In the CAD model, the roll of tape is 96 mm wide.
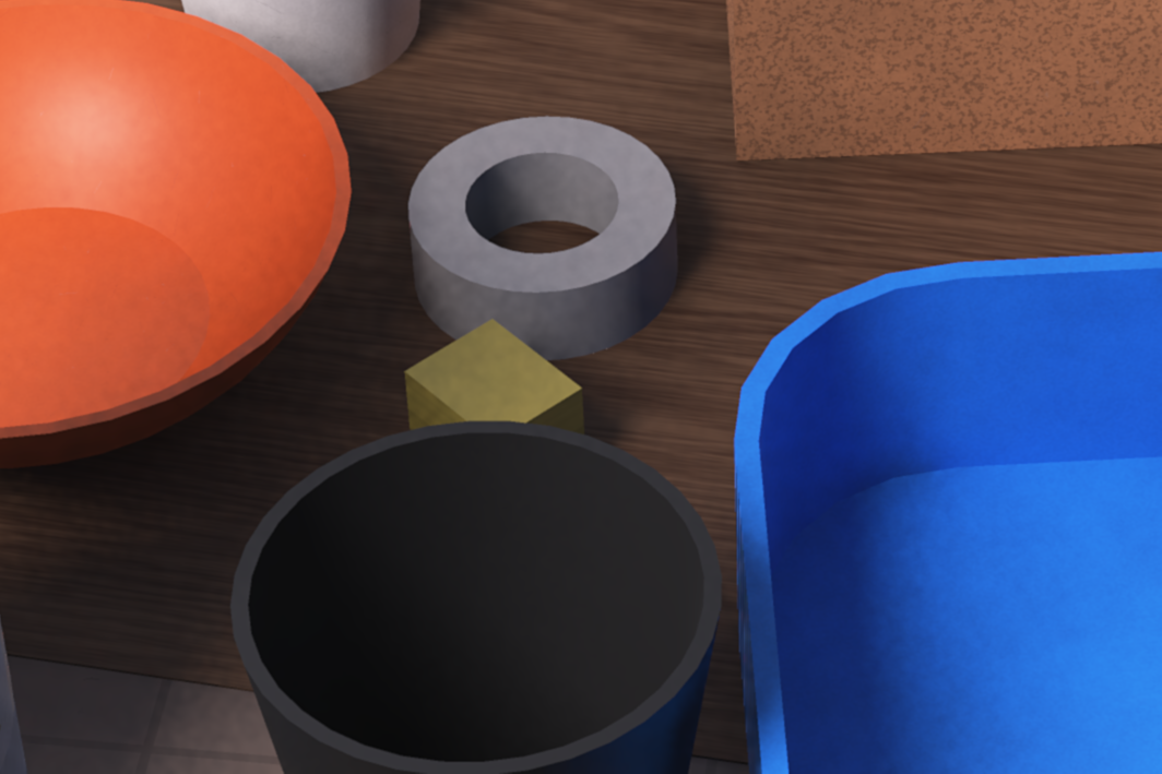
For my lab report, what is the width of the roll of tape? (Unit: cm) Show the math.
Real span = 9.6 cm, as given
Answer: 9.6 cm
